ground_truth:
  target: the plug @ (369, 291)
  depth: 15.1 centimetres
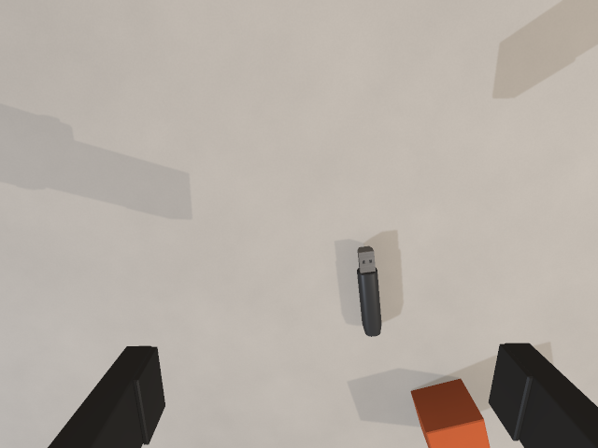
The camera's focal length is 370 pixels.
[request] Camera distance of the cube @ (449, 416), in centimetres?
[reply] 15.8 centimetres
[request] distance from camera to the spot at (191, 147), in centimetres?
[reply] 14.1 centimetres
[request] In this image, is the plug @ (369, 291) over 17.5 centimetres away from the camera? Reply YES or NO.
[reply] NO
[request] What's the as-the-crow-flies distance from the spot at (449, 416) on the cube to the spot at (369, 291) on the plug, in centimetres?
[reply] 6.6 centimetres
